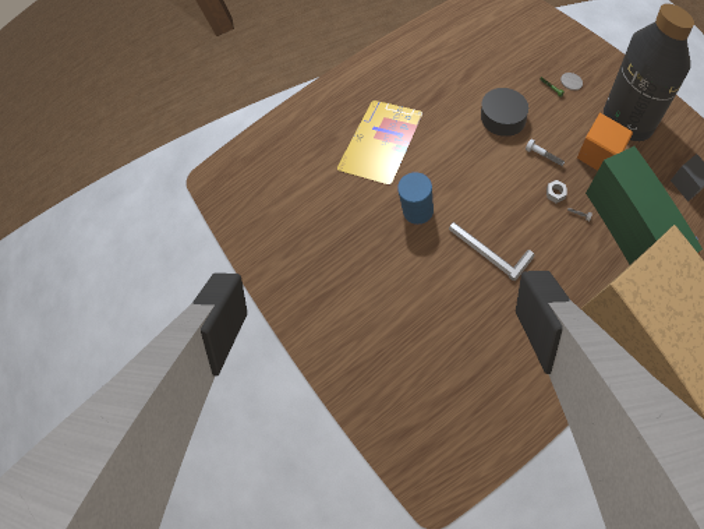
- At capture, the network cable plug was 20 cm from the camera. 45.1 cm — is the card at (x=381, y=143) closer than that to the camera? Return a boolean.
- True
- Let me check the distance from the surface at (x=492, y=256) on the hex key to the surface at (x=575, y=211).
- 8.3 cm
